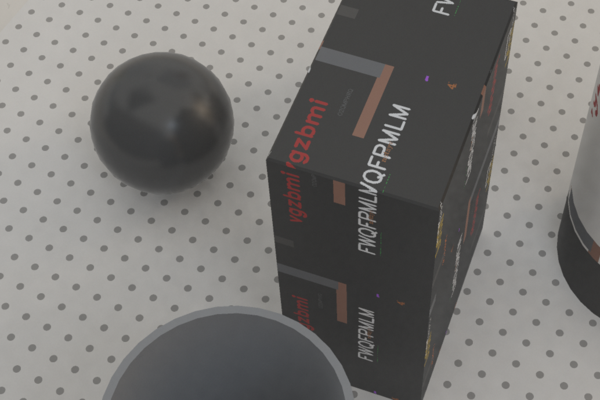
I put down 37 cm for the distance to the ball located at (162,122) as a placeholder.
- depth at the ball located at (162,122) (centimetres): 57
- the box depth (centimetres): 43
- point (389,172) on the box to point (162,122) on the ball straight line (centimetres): 17
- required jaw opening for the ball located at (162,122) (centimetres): 6
